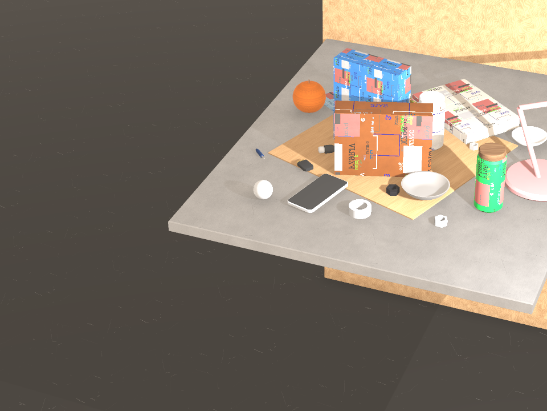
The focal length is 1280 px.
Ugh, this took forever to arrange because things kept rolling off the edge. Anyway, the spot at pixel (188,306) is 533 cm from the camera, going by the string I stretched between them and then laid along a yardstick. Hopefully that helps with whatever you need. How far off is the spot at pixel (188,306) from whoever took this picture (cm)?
533
